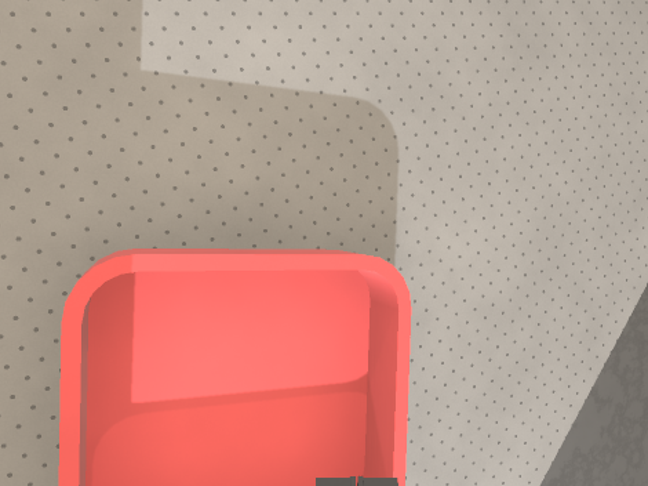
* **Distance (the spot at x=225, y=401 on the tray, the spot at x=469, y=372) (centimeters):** 13.6
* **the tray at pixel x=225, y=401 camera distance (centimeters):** 23.5
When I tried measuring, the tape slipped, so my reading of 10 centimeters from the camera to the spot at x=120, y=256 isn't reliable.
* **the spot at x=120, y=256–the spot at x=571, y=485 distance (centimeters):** 127.6
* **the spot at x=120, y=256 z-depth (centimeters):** 19
